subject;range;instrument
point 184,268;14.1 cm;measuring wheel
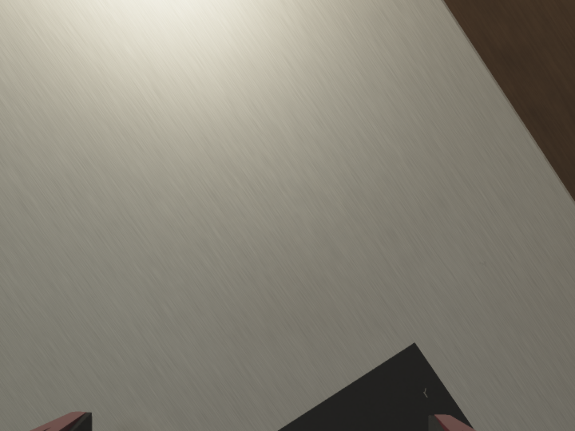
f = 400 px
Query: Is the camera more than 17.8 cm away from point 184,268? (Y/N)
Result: N
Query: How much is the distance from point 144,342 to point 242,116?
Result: 8.6 cm
